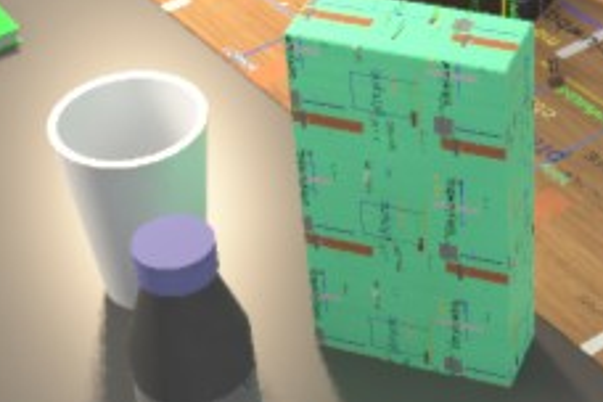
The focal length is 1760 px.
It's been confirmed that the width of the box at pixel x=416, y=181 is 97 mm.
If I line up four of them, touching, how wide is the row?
388 mm.
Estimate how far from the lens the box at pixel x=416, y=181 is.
708 mm.
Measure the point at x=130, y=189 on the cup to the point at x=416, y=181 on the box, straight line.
132 mm.
